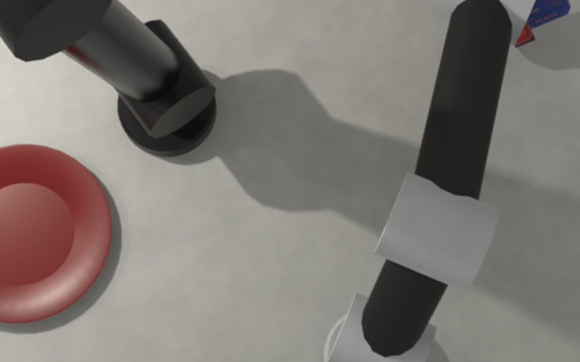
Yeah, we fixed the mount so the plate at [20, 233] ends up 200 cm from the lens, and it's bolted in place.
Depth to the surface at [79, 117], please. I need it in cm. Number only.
205.4
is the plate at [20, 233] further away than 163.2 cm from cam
Yes.
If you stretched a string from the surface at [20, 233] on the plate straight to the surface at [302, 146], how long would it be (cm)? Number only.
52.1
